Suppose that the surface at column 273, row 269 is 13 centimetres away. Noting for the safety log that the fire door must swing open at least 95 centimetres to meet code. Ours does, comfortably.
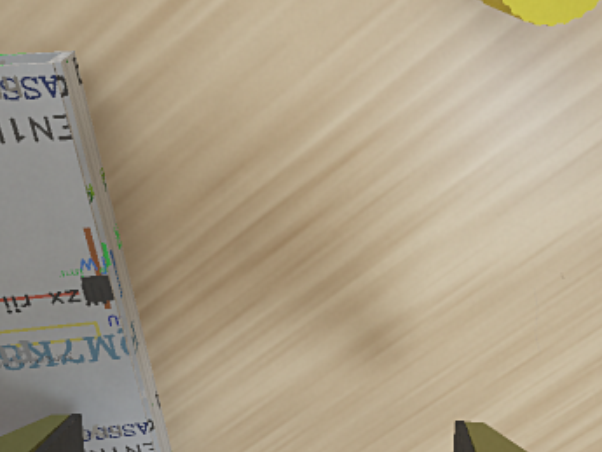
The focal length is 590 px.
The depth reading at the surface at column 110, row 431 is 14 centimetres.
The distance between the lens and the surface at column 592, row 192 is 13 centimetres.
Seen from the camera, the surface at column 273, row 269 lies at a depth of 13 centimetres.
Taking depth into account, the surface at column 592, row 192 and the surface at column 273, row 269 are 7 centimetres apart.
